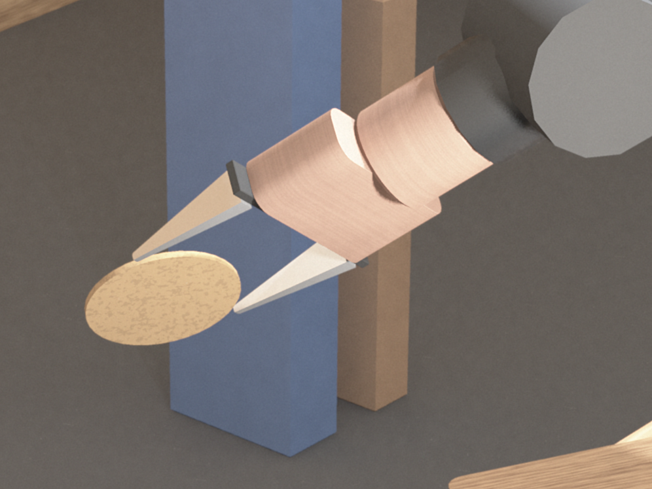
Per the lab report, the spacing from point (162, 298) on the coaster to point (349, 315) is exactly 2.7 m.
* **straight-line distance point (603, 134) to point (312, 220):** 0.25 m.
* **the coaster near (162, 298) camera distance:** 2.13 m.
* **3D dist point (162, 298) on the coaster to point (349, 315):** 2.7 m.
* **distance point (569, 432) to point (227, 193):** 2.84 m.
